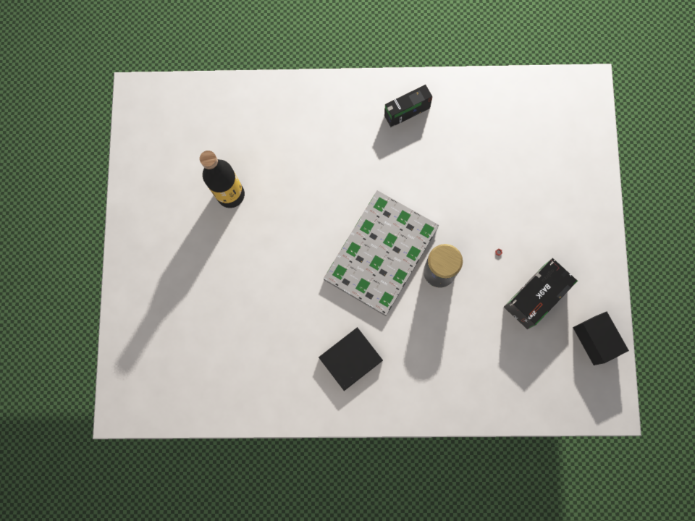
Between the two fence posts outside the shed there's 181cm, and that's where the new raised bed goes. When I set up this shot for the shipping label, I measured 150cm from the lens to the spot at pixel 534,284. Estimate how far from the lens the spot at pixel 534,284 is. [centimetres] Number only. 150
